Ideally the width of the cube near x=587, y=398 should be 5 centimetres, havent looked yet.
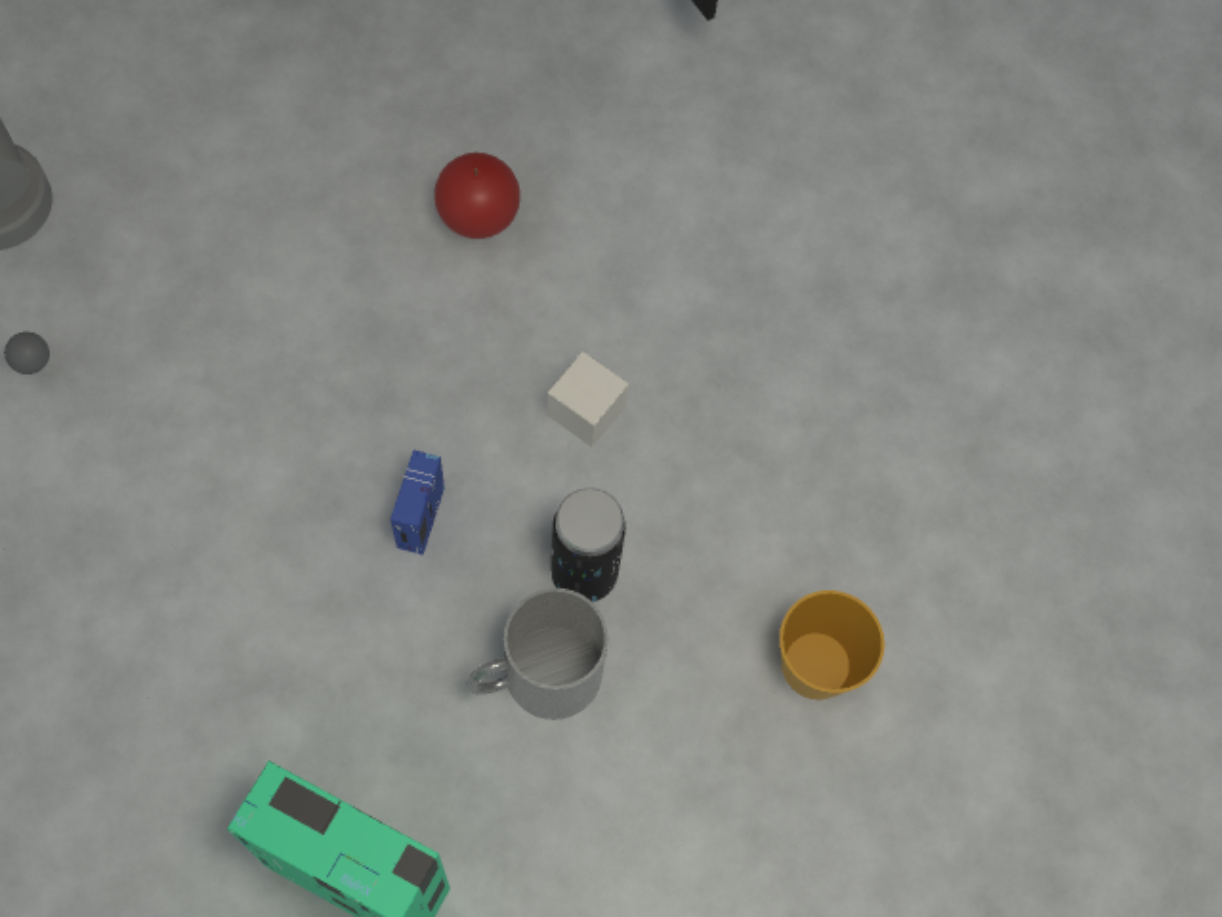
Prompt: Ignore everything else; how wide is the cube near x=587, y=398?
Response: 6.1 centimetres

